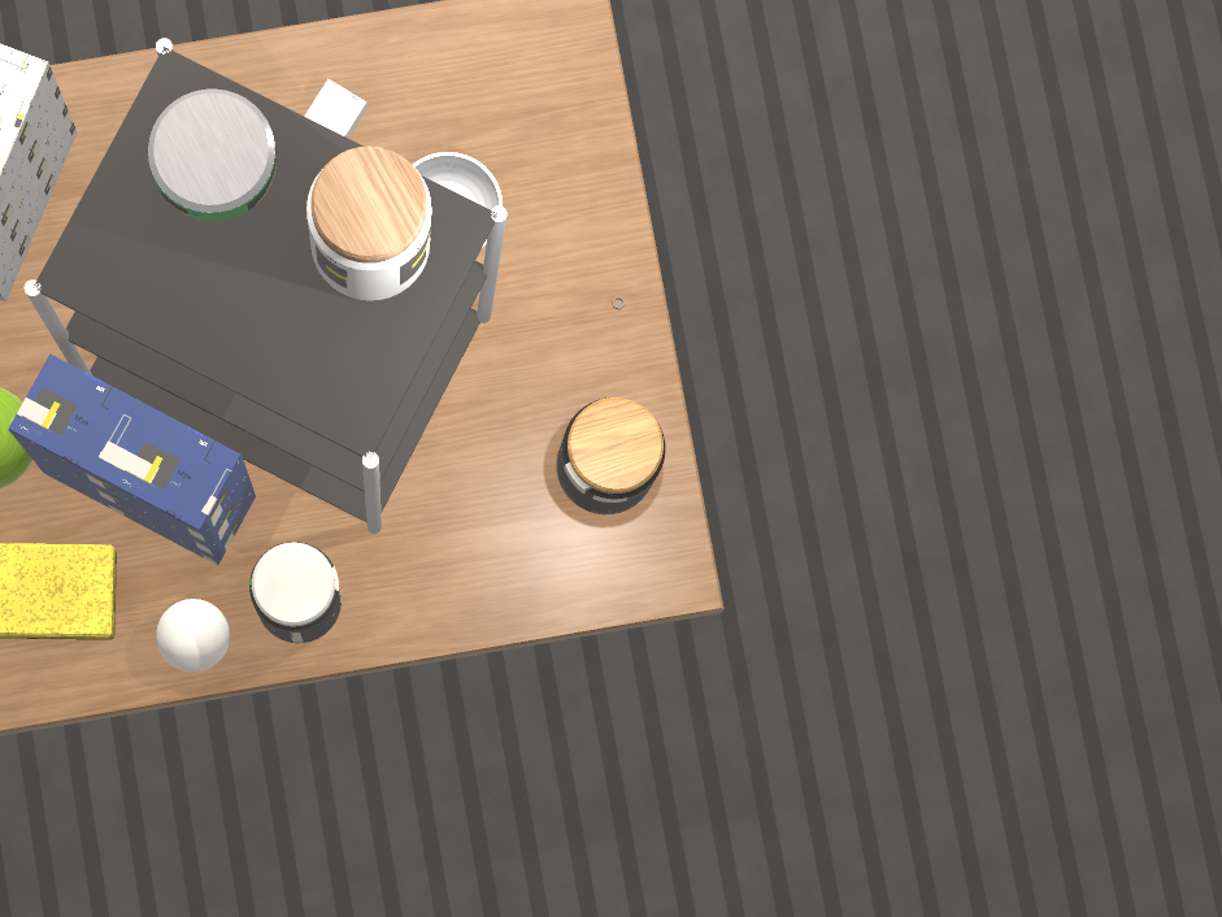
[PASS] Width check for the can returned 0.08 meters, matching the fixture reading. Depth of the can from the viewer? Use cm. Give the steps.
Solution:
True size ≈ 8.0 cm (your figure)
Endpoints: (151, 167), (273, 143)
Size in pixels = √((273 − 151)² + (167 − 143)²) = 124 px
Focal length ≈ 2980 px
Depth = focal length × true size / size in pixels = 2980 × 8.0 / 124 = 192.3 cm
